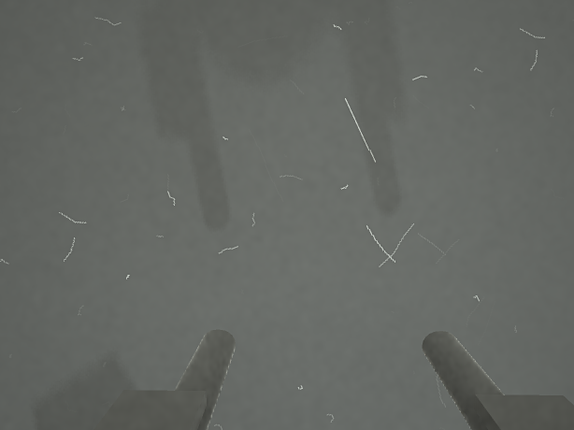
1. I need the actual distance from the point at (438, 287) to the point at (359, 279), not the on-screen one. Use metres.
Close to 0.041 m.
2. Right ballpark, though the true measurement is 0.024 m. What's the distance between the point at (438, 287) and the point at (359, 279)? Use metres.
It comes to 0.024 m.
